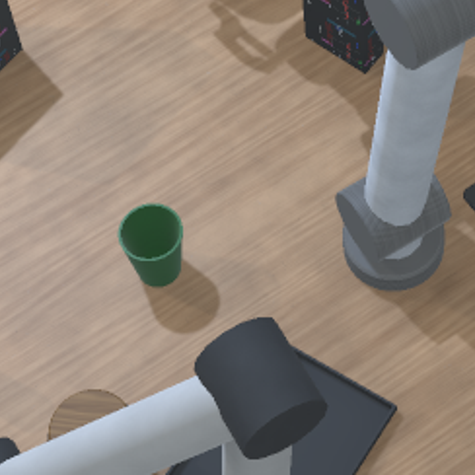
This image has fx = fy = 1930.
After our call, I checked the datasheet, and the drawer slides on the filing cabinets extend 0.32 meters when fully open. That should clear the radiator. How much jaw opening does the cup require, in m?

0.07 meters

